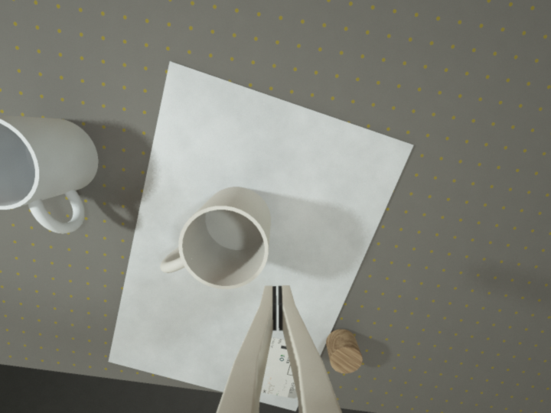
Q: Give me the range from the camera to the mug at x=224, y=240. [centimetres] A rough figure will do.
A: 31 cm
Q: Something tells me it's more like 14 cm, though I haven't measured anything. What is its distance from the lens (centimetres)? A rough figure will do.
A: 31 cm
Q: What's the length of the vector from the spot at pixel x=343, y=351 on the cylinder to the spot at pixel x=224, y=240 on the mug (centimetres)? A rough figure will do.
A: 18 cm
